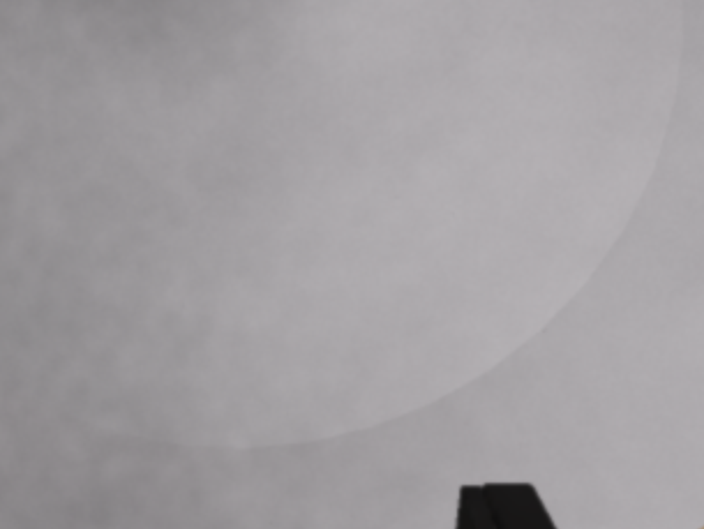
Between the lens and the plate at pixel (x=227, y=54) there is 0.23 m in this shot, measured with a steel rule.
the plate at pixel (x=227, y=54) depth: 0.23 m.
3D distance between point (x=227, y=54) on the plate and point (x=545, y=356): 0.122 m.
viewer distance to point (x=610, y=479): 0.3 m.
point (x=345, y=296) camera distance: 0.268 m.
